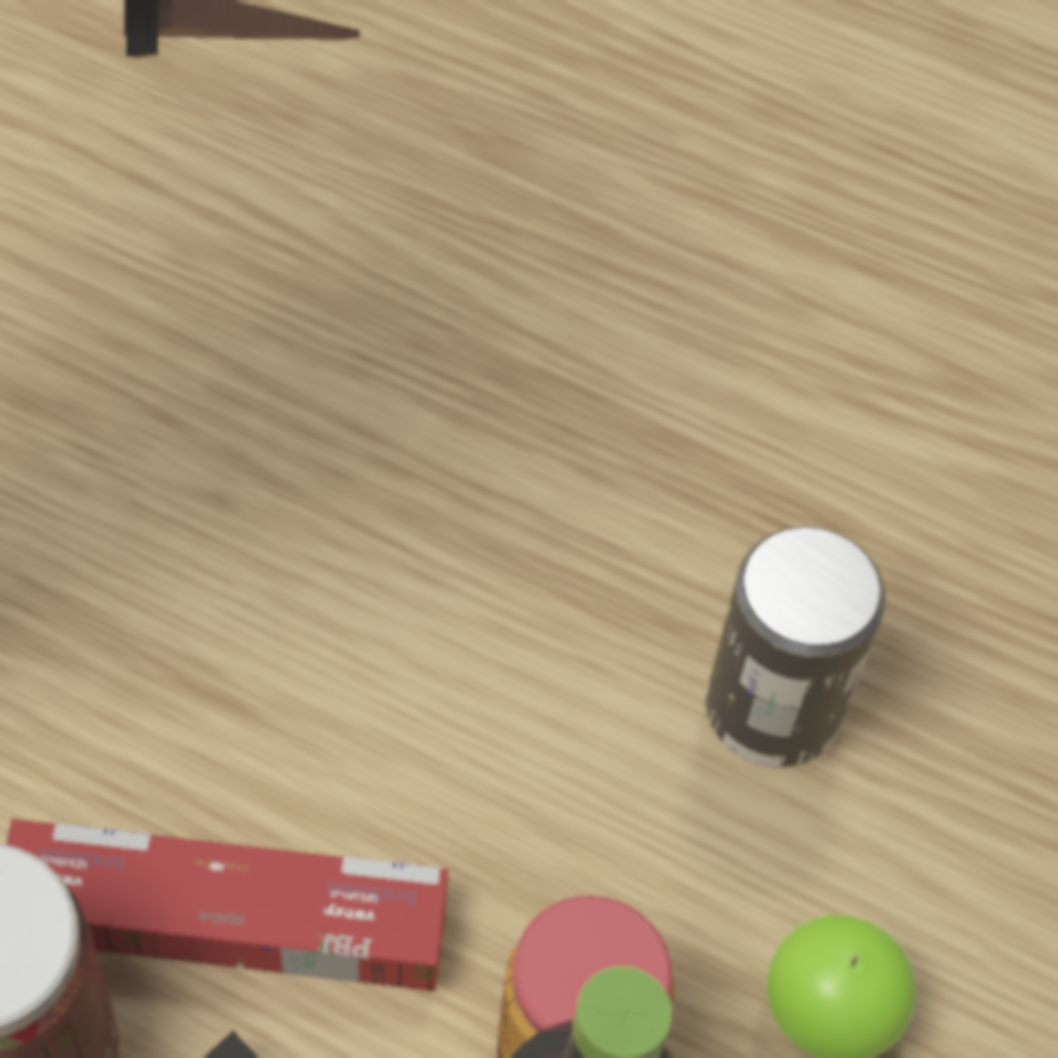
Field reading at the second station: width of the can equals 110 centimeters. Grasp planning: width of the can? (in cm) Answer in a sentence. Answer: That 110 centimeters doesn't fit this picture. I'd estimate 6.3 centimeters.
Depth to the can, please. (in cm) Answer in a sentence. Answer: I'd estimate 100.9 centimeters.
